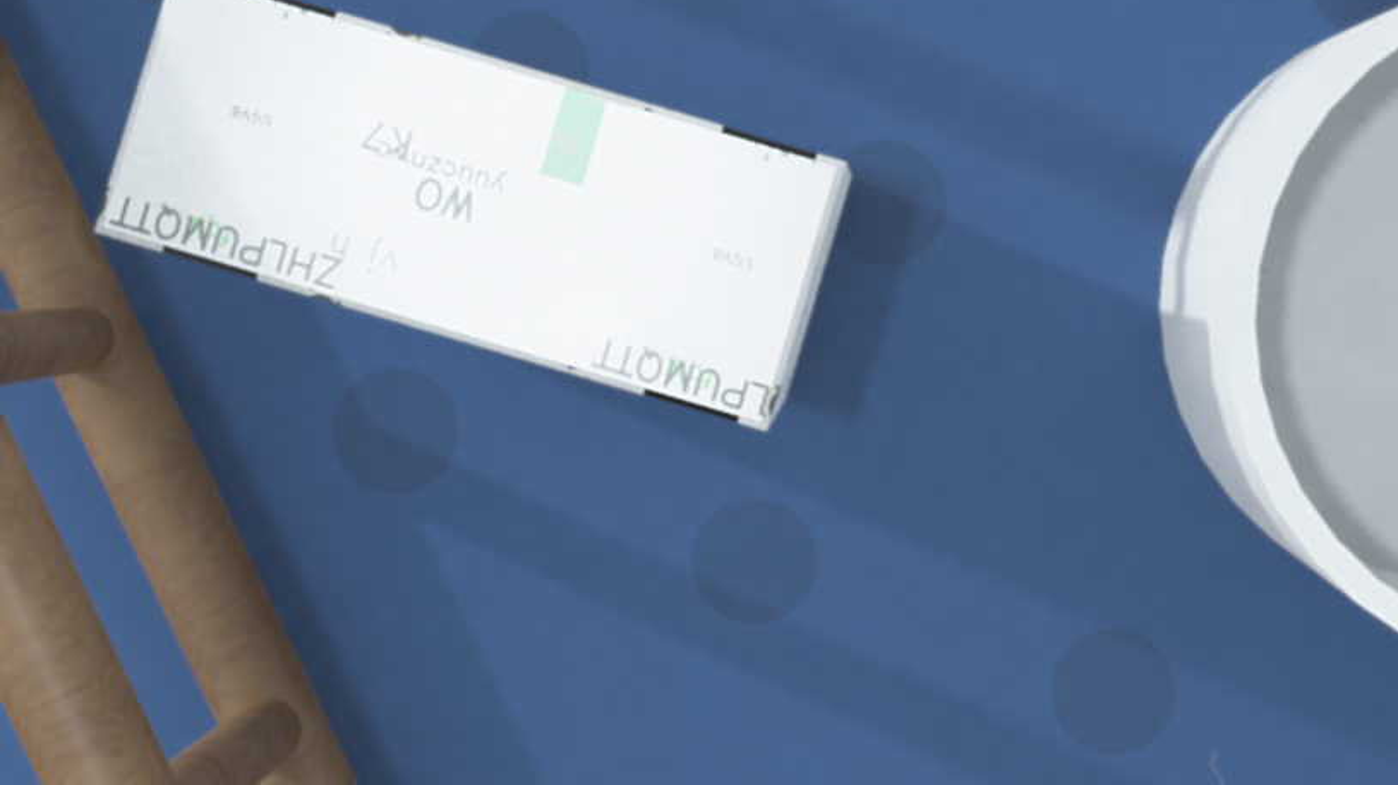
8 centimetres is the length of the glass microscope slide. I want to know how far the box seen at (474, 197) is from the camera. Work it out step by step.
Actual span: about 7.1 cm
Edge pixels: (134, 97), (813, 298)
Span in pixels = sqrt((813 - 134)^2 + (298 - 97)^2) = 708 px
Focal length: about 3760 px
Distance from the camera = focal length * actual span / span in pixels = 3760 * 7.1 / 708 = 37.7 cm
